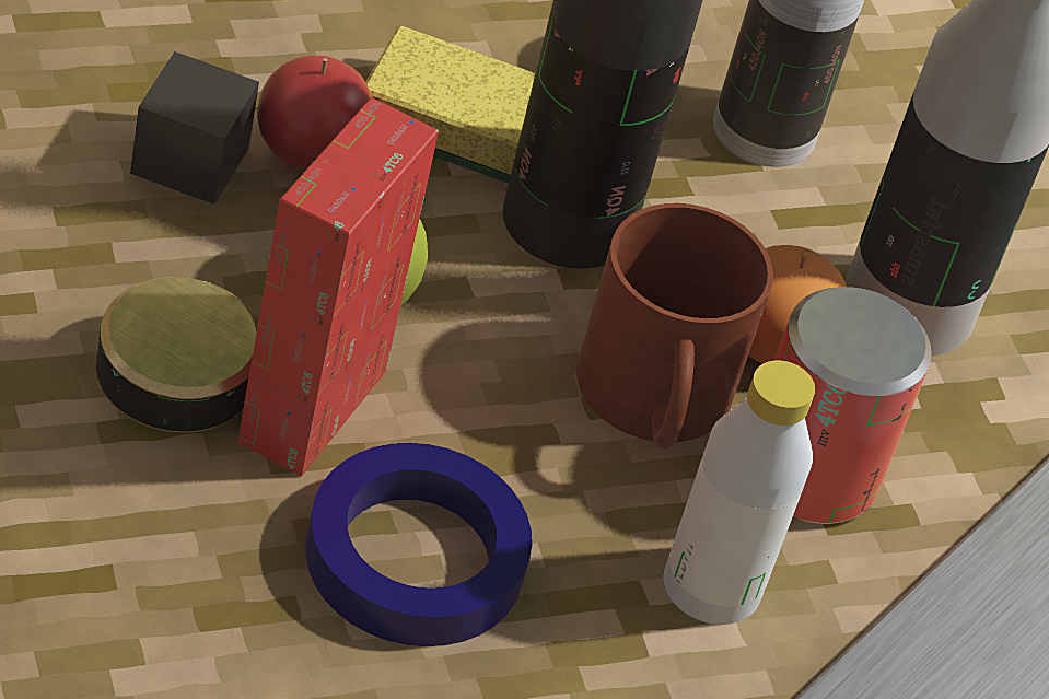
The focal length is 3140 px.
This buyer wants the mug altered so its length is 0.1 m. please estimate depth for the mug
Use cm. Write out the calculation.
Real size ≈ 12.6 cm
Endpoints: (634, 435), (709, 209)
Size in the image = √((709 − 634)² + (435 − 209)²) = 238 px
Distance from the camera = focal length × real size / size in the image = 3140 × 12.6 / 238 = 166.2 cm
